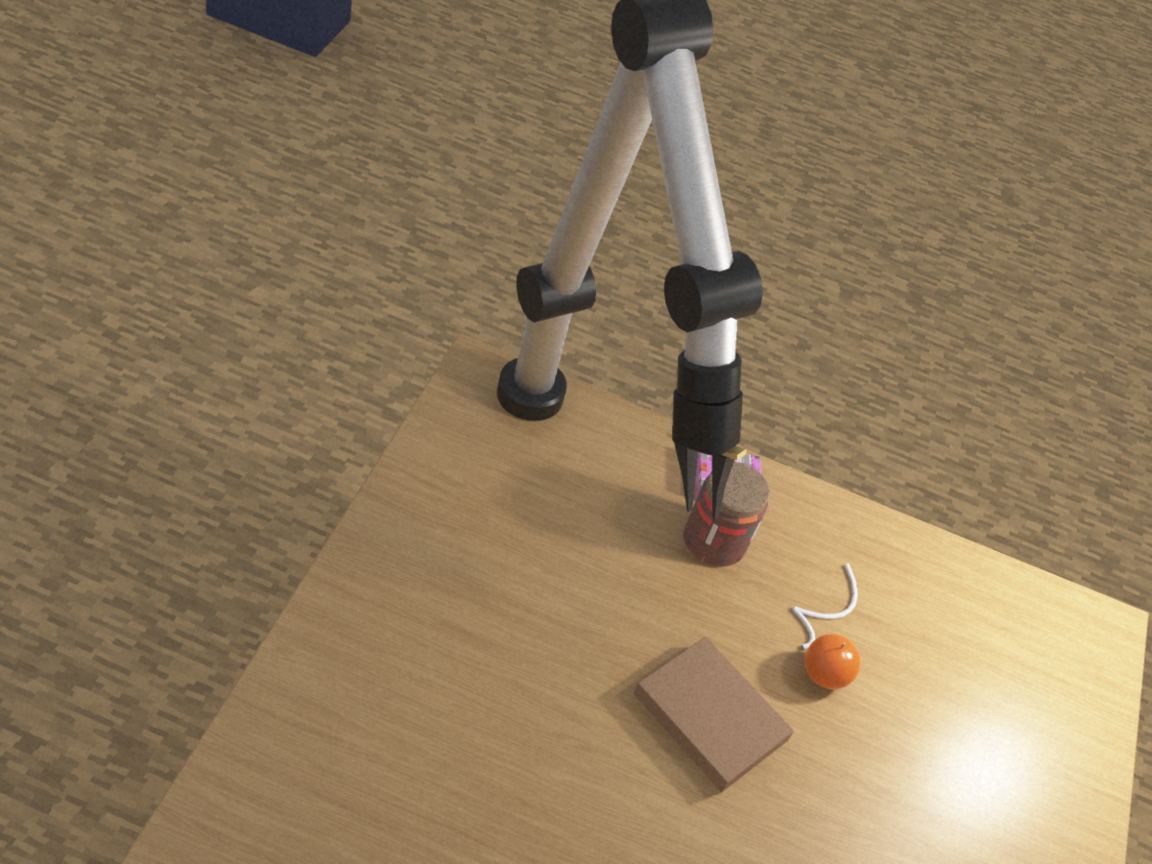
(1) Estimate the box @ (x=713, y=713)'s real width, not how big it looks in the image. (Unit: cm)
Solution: Approximately 15 cm.
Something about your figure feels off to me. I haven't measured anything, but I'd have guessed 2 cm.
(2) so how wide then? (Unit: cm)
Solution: Approximately 15 cm.
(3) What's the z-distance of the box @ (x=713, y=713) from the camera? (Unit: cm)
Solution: Approximately 151 cm.
